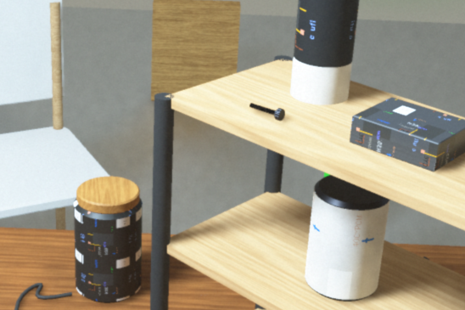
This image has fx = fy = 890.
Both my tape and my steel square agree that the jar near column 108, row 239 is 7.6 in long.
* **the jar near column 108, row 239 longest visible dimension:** 7.6 in
